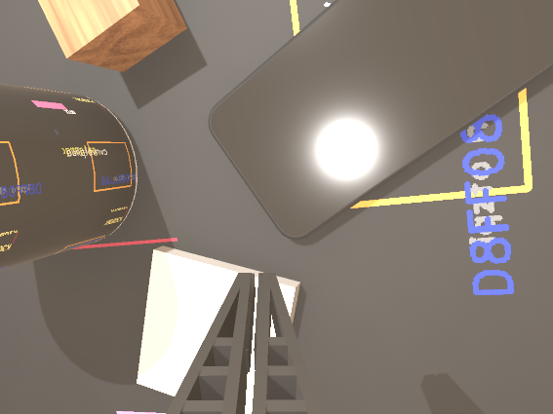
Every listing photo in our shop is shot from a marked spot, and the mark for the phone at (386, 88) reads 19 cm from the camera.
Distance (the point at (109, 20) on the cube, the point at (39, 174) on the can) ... 6.5 cm.
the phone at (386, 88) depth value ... 19 cm.
